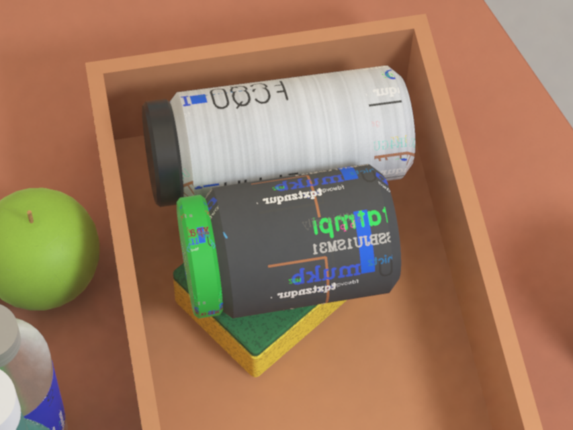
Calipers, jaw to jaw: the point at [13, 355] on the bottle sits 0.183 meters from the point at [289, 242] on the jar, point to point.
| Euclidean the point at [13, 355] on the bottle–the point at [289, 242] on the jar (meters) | 0.183 |
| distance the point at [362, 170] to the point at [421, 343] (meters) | 0.142 |
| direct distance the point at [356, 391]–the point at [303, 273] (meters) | 0.118 |
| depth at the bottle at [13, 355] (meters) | 0.962 |
